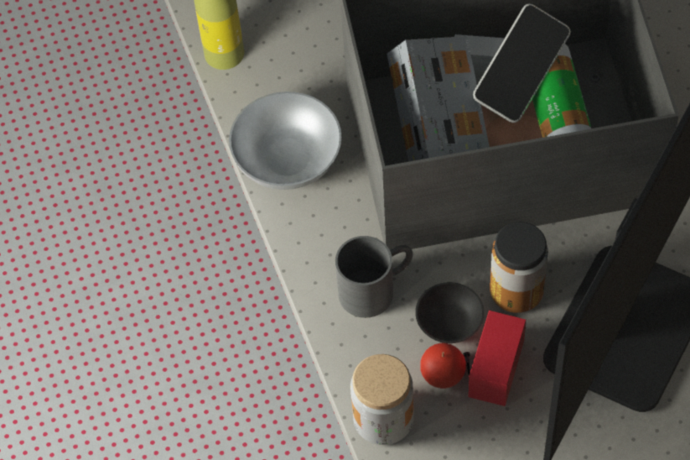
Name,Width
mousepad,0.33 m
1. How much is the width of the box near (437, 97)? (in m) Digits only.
0.11
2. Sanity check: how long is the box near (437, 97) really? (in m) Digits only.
0.16
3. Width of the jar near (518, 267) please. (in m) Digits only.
0.07
